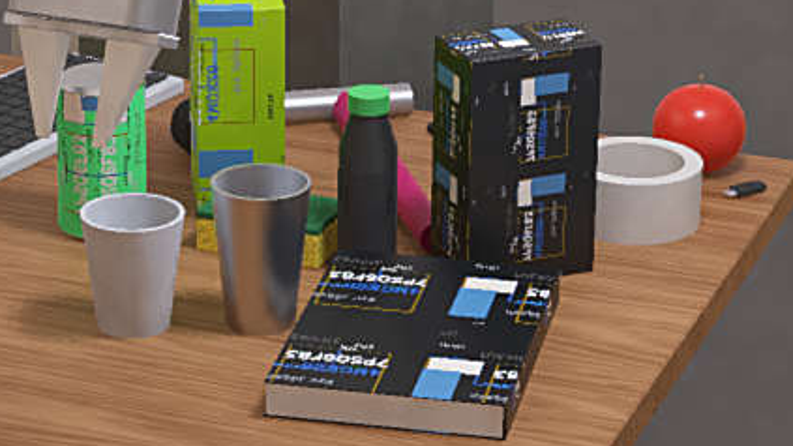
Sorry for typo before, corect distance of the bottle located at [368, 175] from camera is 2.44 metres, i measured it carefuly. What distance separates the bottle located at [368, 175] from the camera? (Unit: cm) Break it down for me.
Depth ≈ 244.0 cm, as given
So the depth is 244.0 cm.
